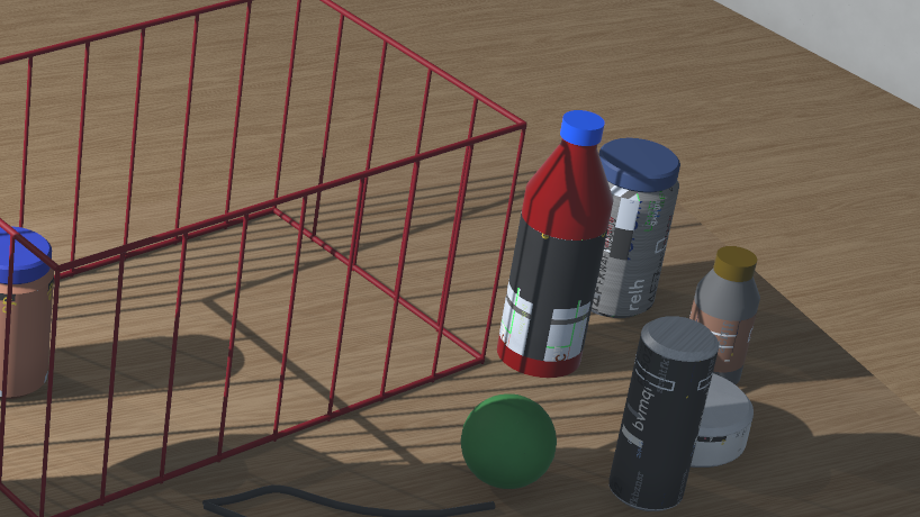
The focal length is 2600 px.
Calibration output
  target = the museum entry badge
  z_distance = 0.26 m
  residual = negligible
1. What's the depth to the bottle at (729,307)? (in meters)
Roughly 1.92 m.
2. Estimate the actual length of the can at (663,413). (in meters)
close to 0.14 m
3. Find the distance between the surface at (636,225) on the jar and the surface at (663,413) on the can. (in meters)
Approximately 0.25 m.
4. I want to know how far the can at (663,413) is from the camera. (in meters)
Maybe 1.77 m.
